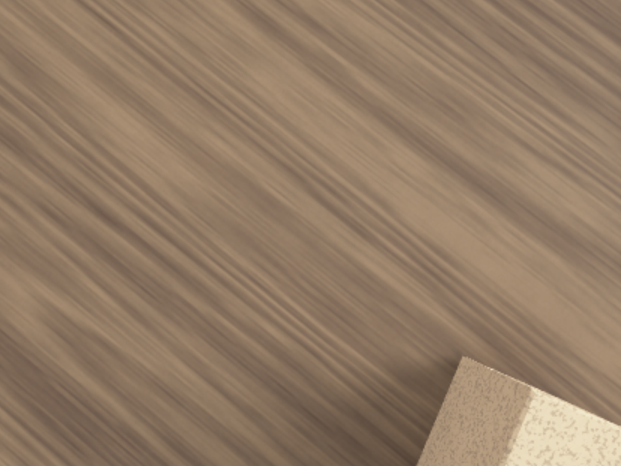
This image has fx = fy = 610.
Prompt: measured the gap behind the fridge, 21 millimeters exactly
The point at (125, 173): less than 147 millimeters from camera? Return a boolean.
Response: false

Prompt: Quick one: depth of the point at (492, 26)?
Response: about 209 millimeters

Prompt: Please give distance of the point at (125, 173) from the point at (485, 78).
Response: about 123 millimeters

